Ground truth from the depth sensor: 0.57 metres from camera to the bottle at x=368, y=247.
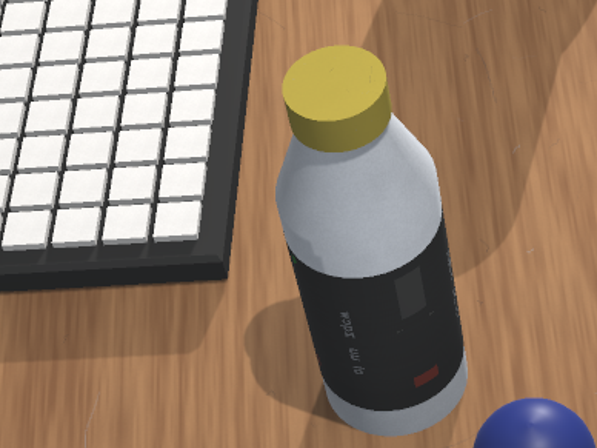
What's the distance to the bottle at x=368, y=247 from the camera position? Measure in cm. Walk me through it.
Depth = 57.0 cm (your figure)
So the depth is 57.0 cm.
